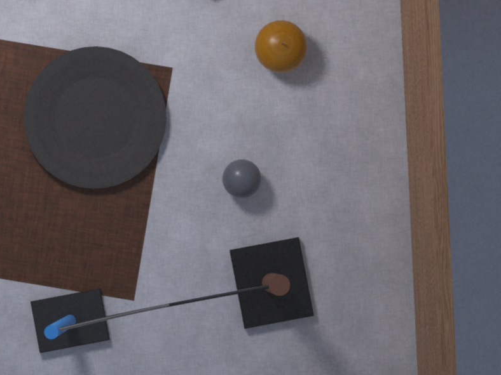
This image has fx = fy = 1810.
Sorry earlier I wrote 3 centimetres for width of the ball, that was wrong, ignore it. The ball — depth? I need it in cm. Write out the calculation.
True size: about 5.7 cm
Endpoints: (222, 178), (260, 178)
Apparent size = 260 - 222 = 38 px
Distance = focal length * true size / apparent size = 1810 * 5.7 / 38 = 271.5 cm
